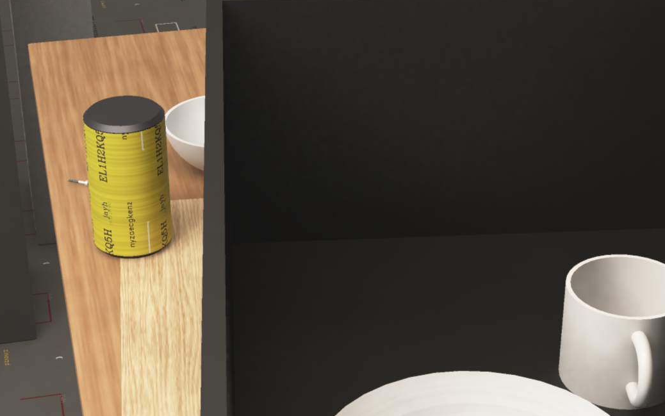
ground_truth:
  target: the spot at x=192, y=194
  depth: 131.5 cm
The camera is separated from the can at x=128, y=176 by 118.1 cm.
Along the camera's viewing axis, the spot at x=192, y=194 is 131.5 cm out.
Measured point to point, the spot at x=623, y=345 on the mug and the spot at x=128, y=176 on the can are 40.2 cm apart.
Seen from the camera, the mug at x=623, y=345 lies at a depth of 101.4 cm.
